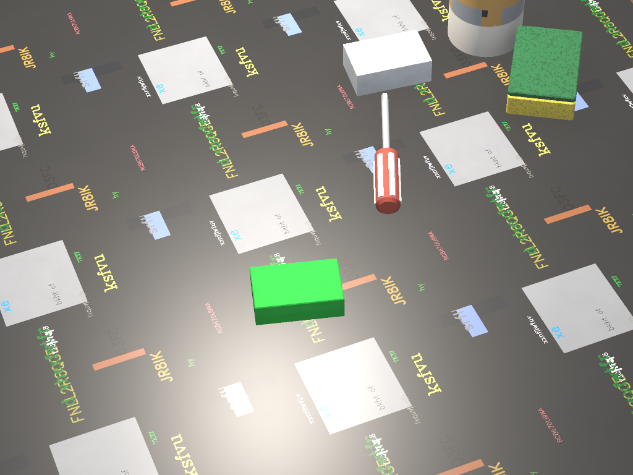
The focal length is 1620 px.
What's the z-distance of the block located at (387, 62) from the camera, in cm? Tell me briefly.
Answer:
Around 161 centimeters.
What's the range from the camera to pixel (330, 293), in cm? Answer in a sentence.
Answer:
Its depth is about 141 centimeters.
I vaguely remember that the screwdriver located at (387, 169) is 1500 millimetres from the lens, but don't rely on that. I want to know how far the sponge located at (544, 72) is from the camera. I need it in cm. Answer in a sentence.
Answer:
It's about 159 centimeters away.
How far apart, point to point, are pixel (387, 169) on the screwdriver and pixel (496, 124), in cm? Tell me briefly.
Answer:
Just about 14 centimeters.
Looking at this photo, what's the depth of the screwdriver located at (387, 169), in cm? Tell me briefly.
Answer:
Depth: 151 centimeters.
